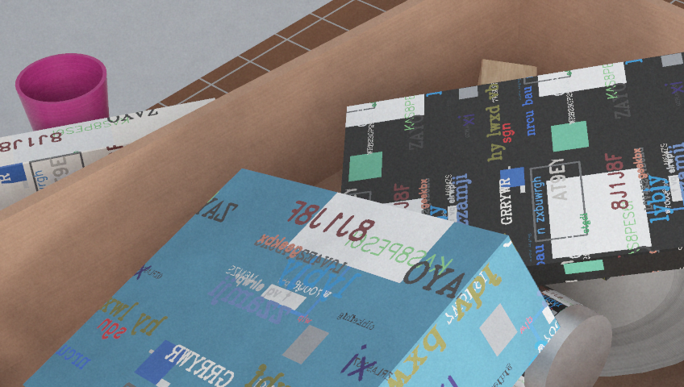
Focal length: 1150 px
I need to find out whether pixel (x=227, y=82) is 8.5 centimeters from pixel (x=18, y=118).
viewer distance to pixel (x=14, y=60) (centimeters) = 219.6
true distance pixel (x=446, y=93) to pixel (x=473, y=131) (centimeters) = 4.4
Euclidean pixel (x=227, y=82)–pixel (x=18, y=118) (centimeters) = 112.3
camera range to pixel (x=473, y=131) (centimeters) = 75.5
